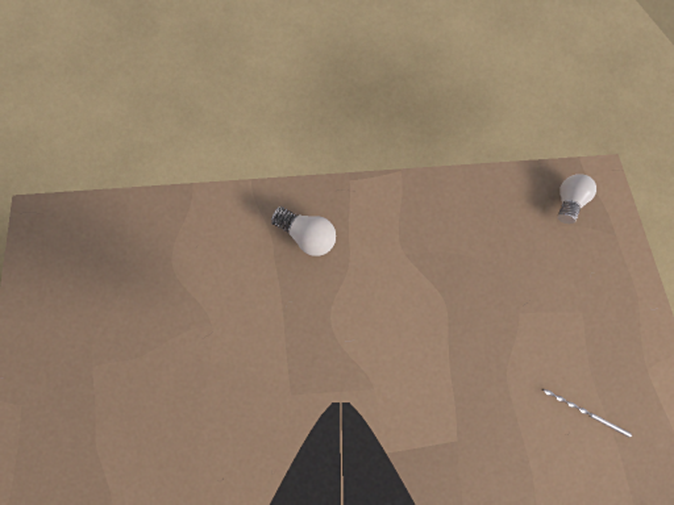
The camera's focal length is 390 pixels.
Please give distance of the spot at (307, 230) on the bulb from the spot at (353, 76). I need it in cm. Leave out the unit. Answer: 14.3
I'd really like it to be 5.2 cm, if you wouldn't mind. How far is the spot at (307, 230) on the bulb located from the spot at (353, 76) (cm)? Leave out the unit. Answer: 14.3
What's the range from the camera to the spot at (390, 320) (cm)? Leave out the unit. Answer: 25.3
